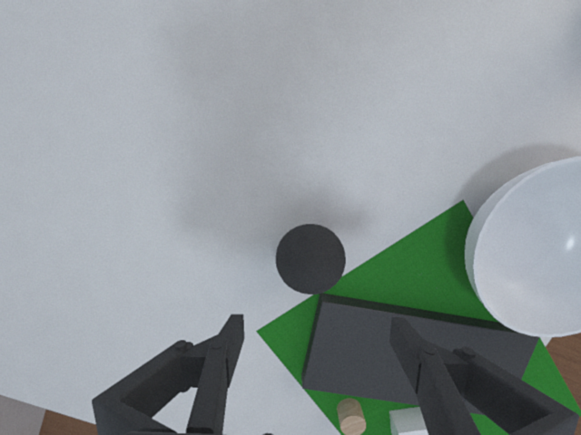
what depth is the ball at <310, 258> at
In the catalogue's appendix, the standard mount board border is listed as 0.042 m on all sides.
0.212 m
